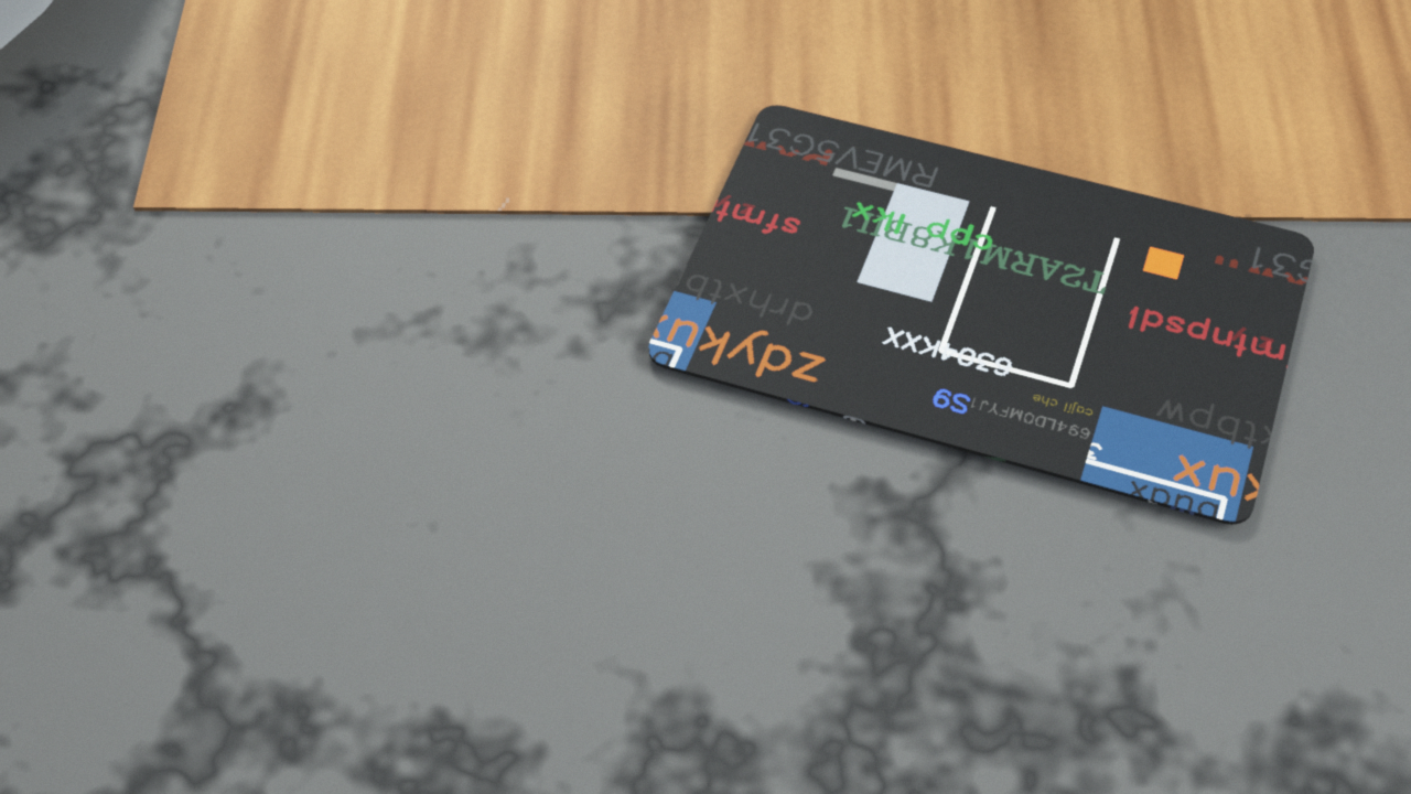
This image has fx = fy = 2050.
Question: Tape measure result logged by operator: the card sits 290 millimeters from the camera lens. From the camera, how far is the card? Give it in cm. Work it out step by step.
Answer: Distance from the camera ~ 29.0 cm (from the question)
So the depth is 29.0 cm.
